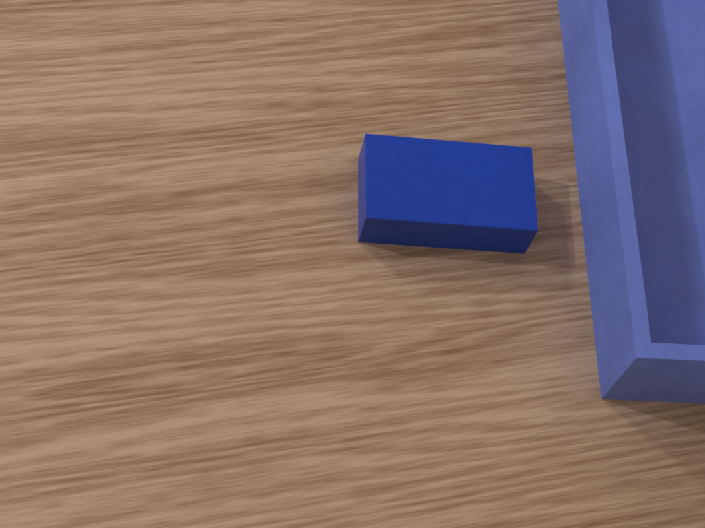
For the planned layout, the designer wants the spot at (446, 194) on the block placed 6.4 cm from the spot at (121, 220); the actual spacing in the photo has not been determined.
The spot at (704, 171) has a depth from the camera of 60.8 cm.
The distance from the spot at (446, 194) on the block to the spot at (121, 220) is 13.8 cm.
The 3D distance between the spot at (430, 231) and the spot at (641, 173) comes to 11.2 cm.
